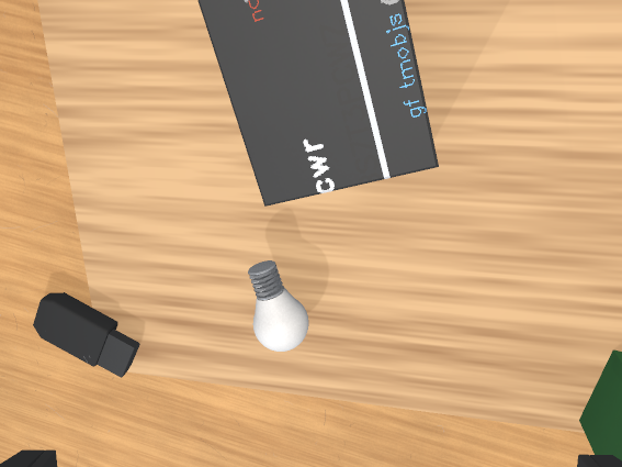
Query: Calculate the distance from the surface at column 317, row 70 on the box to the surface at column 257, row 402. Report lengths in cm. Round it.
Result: 16
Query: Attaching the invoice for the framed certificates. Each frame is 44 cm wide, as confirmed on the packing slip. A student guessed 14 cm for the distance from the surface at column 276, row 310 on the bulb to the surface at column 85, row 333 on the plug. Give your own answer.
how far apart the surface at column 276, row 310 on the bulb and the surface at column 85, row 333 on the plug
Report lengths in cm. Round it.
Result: 10
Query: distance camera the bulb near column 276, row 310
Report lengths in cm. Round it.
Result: 19
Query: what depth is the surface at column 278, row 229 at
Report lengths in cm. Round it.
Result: 20
